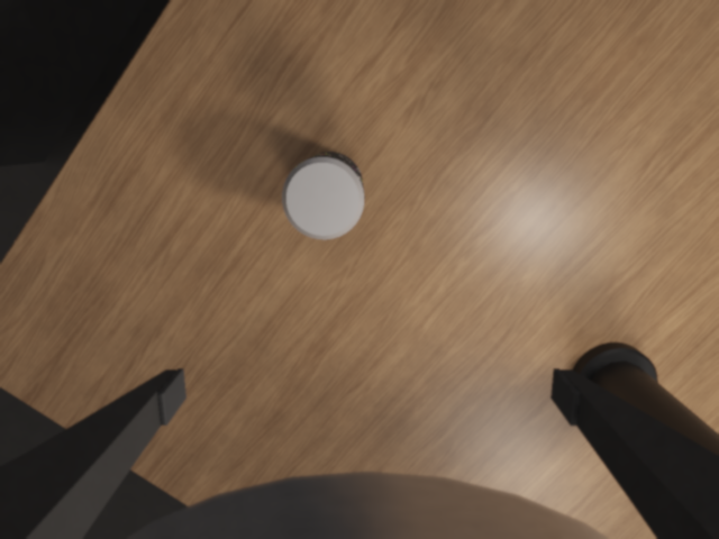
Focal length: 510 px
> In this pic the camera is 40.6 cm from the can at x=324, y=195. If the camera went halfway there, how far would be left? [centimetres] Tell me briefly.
Going by the figure you gave, it's 20.3 cm.
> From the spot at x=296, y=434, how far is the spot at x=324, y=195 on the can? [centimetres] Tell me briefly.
It comes to 32 cm.
